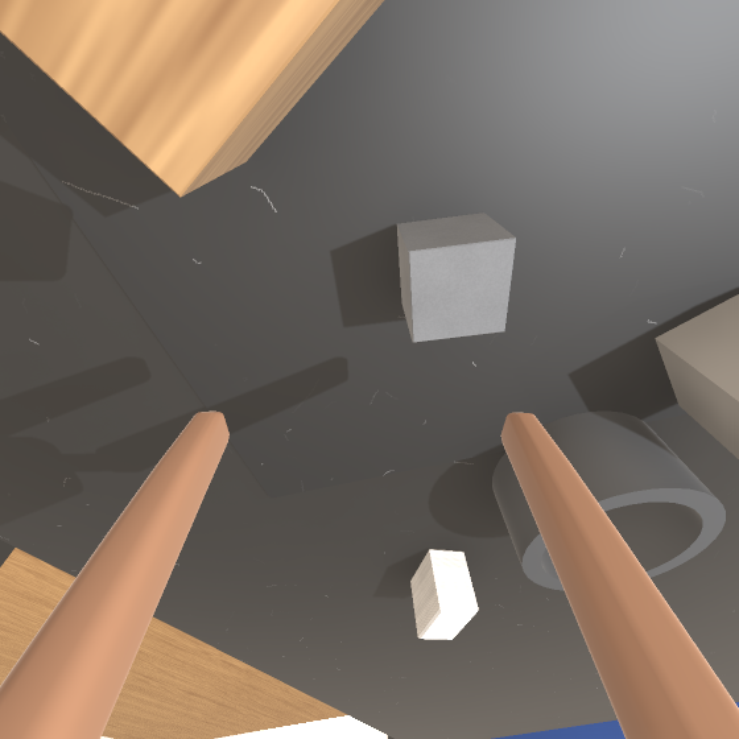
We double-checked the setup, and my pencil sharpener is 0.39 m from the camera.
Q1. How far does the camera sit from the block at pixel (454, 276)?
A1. ~0.111 m.

